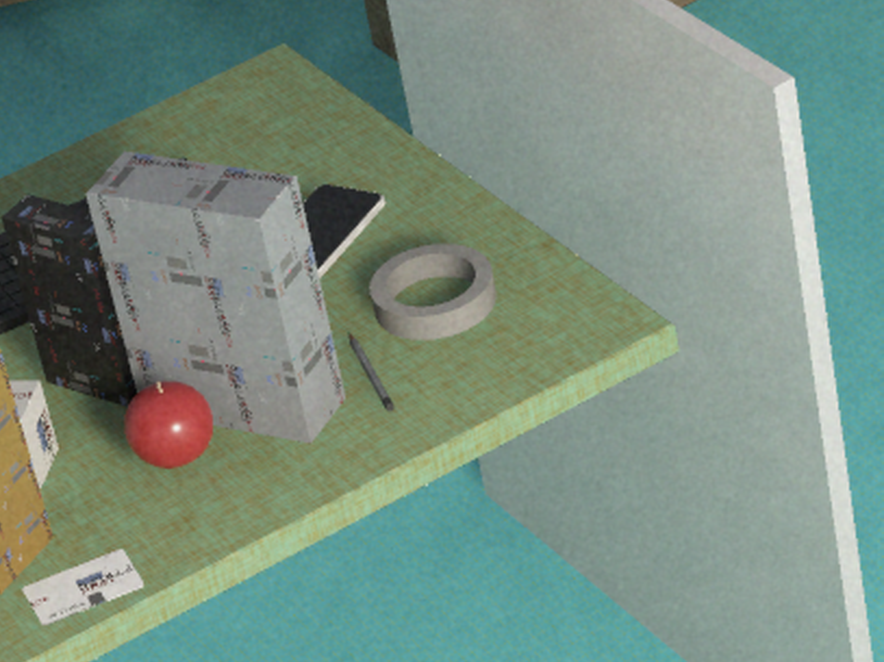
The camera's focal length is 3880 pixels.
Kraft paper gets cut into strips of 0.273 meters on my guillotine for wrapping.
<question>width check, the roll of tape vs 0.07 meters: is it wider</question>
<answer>Yes.</answer>
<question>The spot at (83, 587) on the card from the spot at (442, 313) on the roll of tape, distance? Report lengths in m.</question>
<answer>0.4 meters.</answer>
